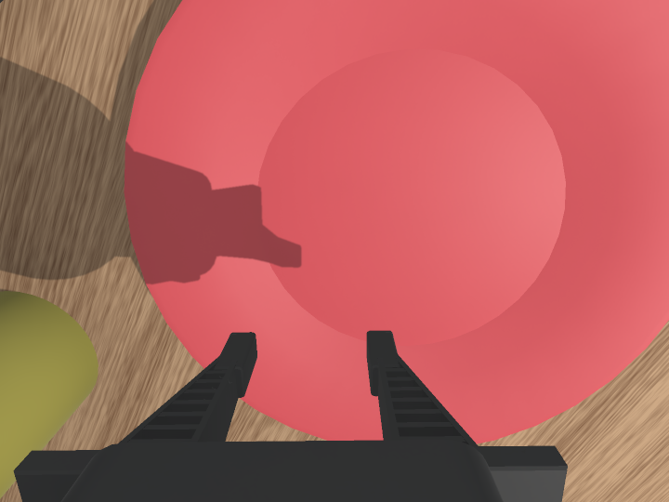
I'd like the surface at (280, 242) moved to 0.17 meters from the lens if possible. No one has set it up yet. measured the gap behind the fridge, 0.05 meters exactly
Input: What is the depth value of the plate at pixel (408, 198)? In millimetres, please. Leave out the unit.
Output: 181
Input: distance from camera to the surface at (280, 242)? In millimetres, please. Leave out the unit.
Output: 191
